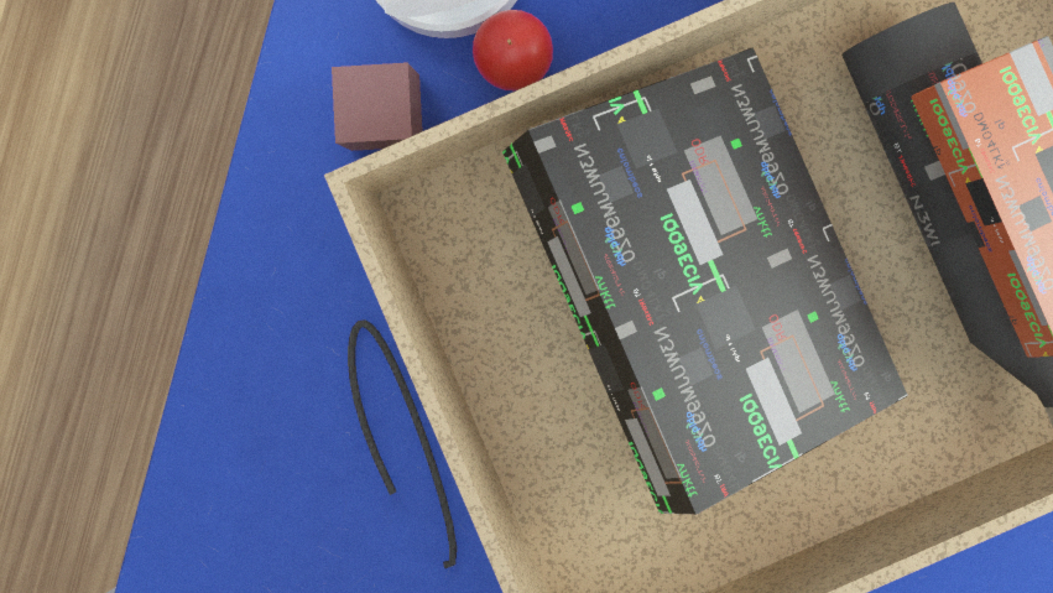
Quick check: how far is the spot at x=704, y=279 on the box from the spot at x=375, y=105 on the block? 27.1 cm
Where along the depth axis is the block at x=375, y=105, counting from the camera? 88 cm
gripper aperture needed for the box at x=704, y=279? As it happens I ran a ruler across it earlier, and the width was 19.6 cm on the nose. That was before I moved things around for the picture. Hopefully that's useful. 19.6 cm
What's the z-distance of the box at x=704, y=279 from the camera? 81.9 cm
